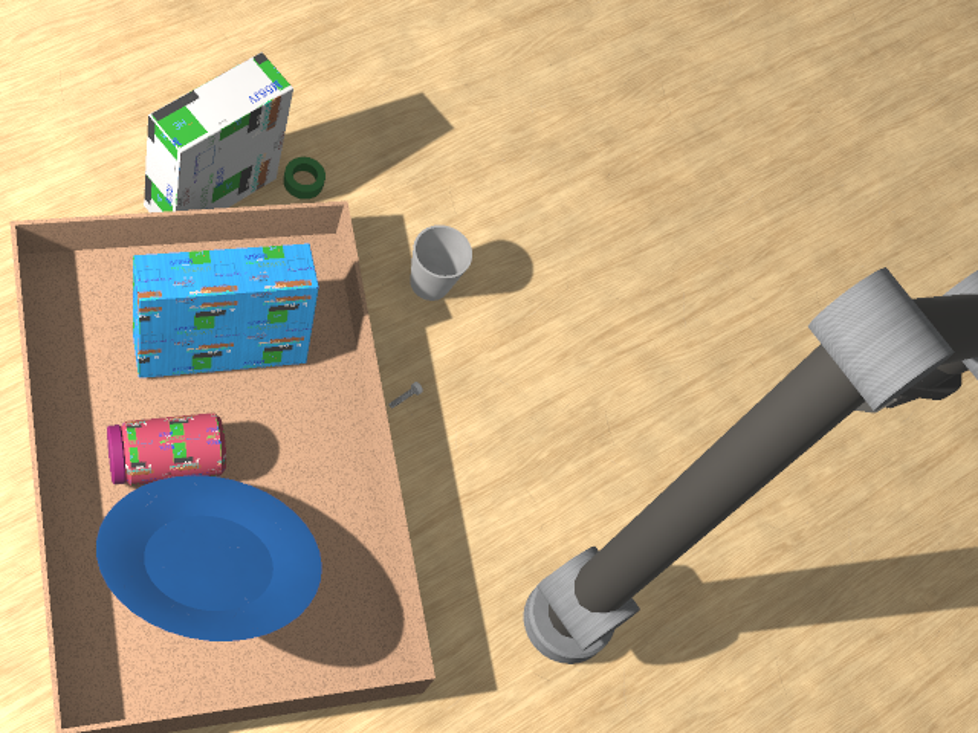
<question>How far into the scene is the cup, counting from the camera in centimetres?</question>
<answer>197</answer>
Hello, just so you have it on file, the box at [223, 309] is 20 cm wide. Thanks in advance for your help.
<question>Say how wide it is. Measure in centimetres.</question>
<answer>20</answer>
